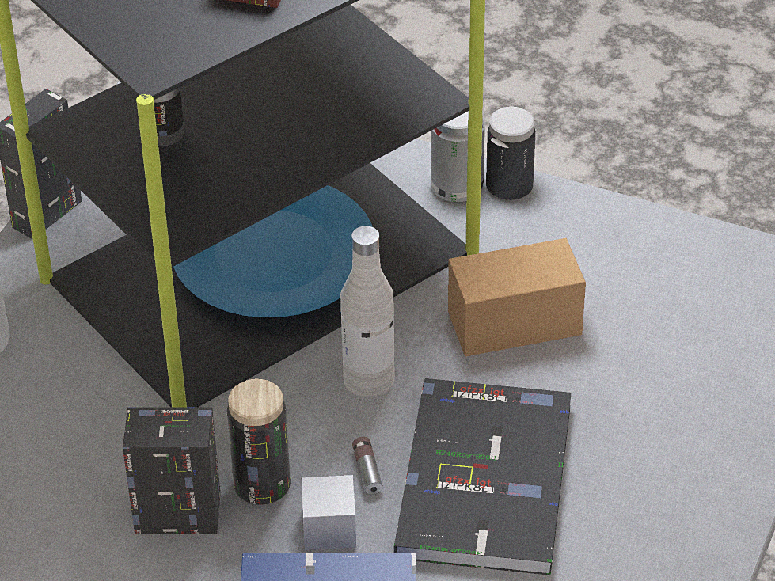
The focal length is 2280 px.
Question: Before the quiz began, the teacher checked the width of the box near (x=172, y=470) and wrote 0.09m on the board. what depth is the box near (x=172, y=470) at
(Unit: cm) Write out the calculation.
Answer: True span = 9.0 cm (your figure)
Opposite edges: (126, 470), (218, 470)
Apparent span = 218 - 126 = 92 px
Distance from the camera = focal length * true span / apparent span = 2280 * 9.0 / 92 = 223.0 cm
